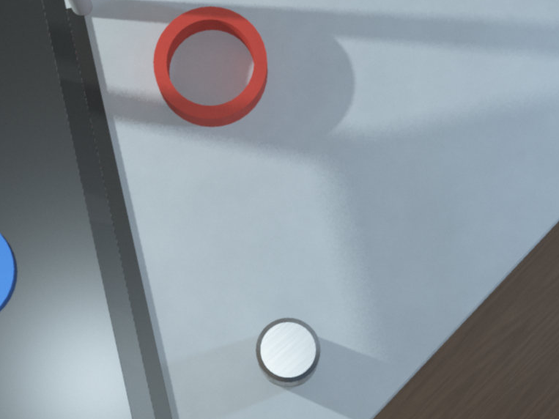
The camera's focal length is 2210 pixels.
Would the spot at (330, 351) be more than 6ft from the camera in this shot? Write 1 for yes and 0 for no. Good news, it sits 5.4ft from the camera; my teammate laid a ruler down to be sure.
0
